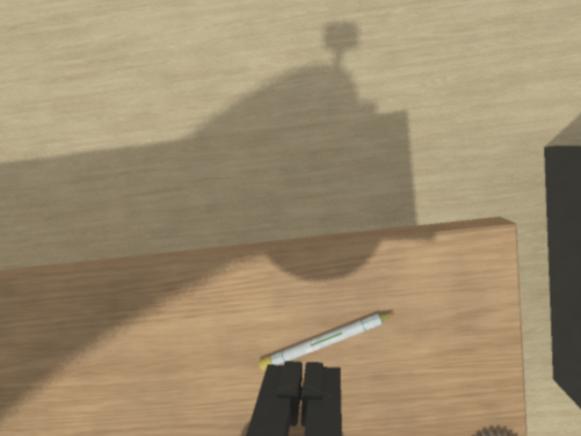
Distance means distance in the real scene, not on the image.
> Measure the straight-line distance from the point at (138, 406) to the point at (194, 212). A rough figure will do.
67 cm
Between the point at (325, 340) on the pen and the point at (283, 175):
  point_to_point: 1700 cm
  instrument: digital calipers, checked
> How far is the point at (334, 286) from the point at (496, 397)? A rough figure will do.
13 cm
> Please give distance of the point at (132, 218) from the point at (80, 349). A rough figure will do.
71 cm
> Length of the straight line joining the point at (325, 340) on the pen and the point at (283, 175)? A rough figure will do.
1700 cm can't be right. It looks like about 66 cm.
